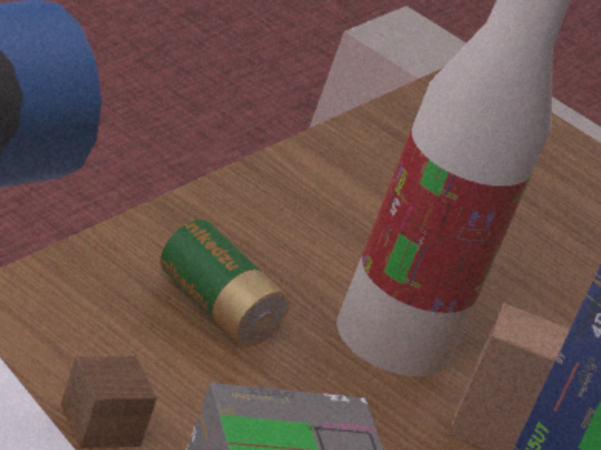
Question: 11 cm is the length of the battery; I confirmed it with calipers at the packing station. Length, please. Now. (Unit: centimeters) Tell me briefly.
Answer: It's 11 cm.

